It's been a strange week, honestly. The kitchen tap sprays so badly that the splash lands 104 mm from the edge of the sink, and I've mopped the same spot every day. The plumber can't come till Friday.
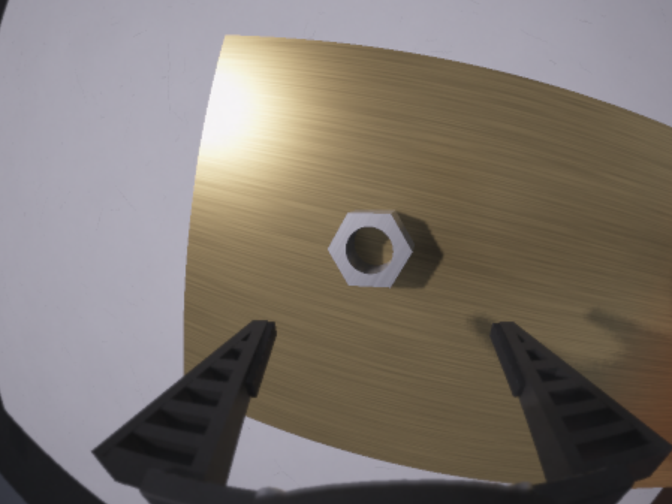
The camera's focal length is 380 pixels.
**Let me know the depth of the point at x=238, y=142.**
about 186 mm

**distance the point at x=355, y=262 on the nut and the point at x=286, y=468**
about 157 mm

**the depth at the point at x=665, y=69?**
about 118 mm

